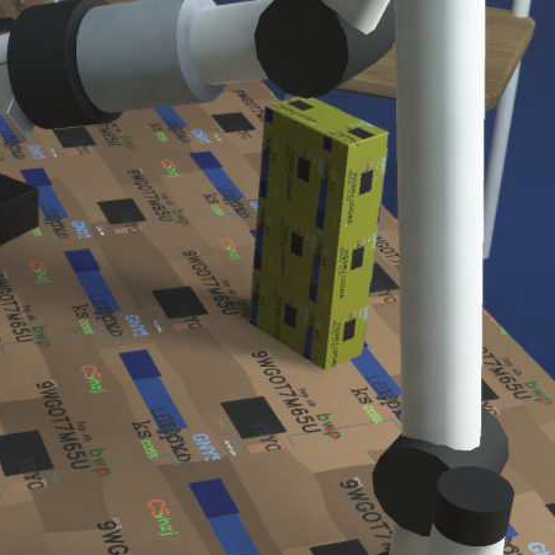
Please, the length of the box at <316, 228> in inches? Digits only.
7.4
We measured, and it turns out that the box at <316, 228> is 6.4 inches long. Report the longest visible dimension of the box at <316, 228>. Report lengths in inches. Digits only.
6.4
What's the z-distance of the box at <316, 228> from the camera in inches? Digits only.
35.6
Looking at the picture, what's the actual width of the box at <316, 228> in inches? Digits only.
3.1
